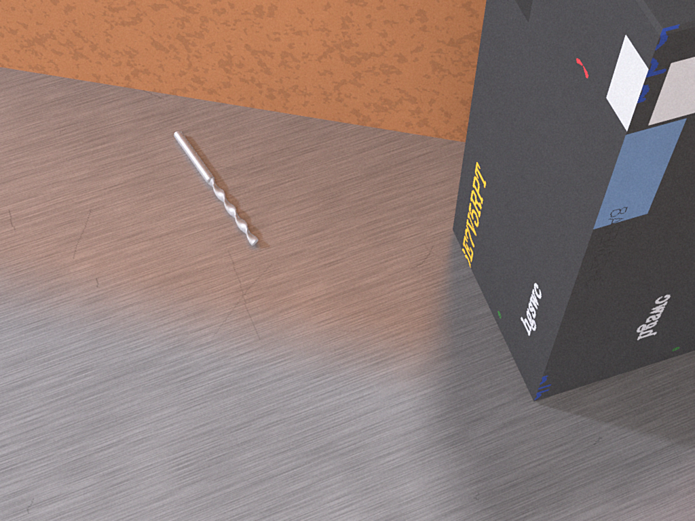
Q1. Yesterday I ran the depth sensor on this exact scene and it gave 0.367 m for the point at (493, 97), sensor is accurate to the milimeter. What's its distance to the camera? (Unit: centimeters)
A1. 36.7 centimetres

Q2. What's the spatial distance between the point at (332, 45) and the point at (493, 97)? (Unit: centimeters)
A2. About 10.9 centimetres

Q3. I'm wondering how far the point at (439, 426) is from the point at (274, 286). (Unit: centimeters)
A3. About 9.2 centimetres

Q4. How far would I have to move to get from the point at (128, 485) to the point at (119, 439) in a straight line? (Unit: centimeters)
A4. About 1.9 centimetres

